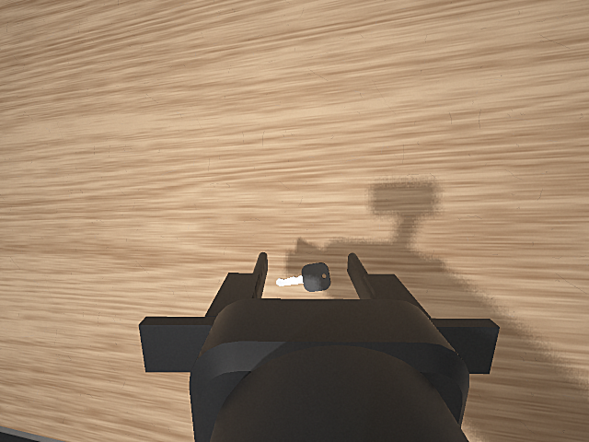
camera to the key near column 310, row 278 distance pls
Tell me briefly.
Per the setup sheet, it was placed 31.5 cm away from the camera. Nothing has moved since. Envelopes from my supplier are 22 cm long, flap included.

The depth is 31.5 cm.

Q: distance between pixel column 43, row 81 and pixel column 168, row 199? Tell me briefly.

33.1 cm

